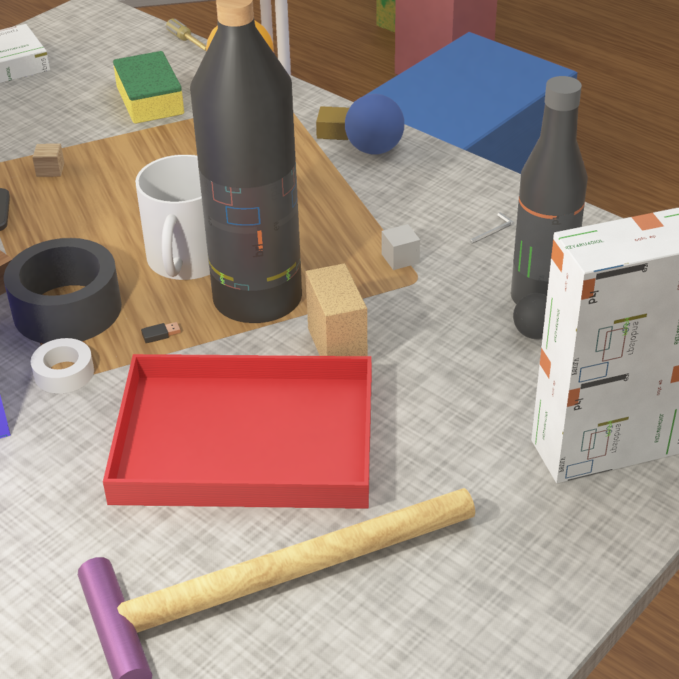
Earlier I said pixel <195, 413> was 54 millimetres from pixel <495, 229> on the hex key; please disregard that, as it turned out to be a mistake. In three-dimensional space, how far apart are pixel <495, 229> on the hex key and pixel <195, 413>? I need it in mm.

392 millimetres

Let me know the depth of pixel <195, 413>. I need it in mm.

1136 millimetres

